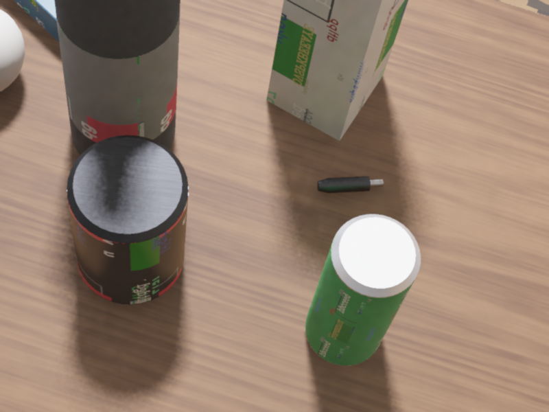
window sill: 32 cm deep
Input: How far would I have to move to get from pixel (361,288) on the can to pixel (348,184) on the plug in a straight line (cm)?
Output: Roughly 17.9 cm in a straight line.
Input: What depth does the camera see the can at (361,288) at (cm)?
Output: The can at (361,288) sits about 65.3 cm away.
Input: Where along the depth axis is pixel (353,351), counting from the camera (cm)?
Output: 73.9 cm.
